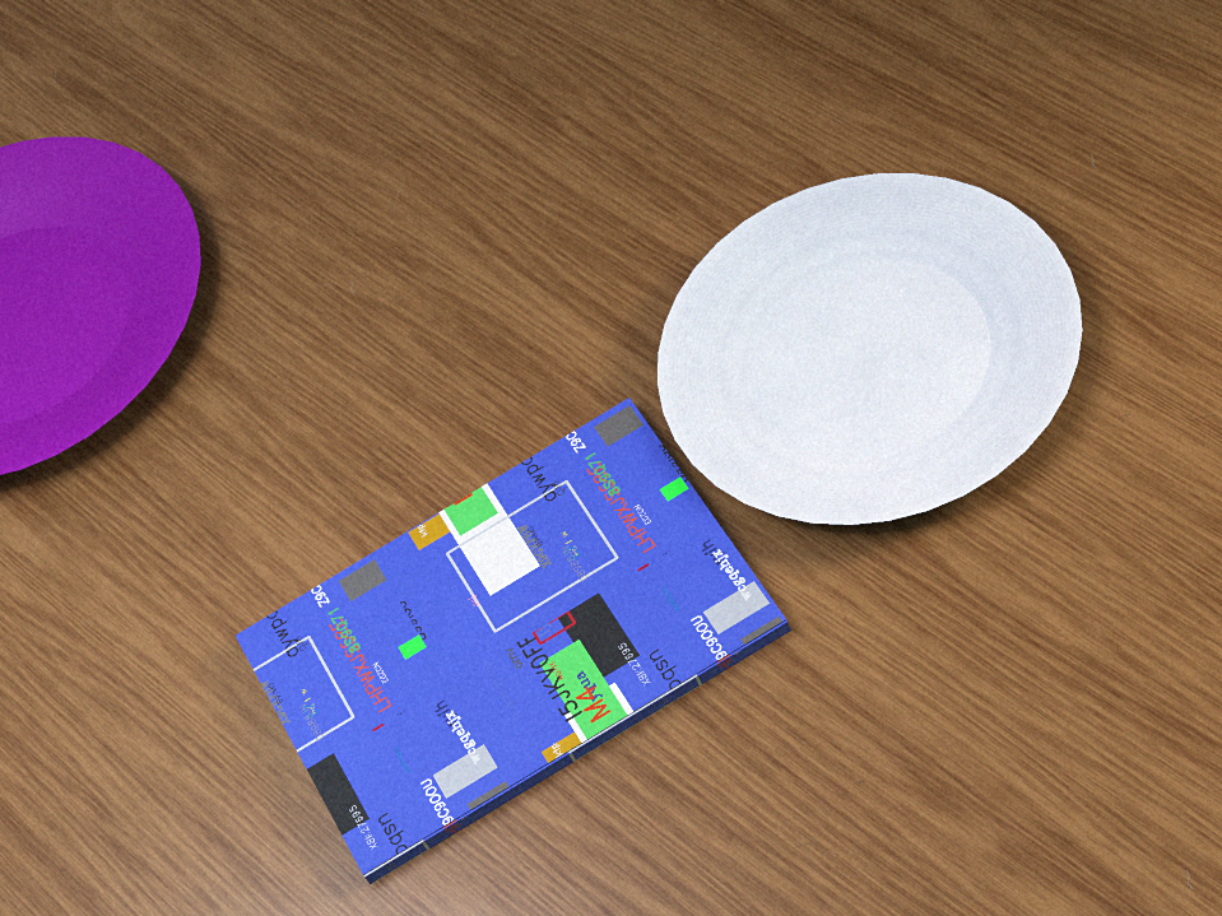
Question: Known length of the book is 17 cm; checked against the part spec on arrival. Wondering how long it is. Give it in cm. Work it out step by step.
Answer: Physical size = 17.0 cm (from the question)
There's nothing to calculate: the length is 17.0 cm.
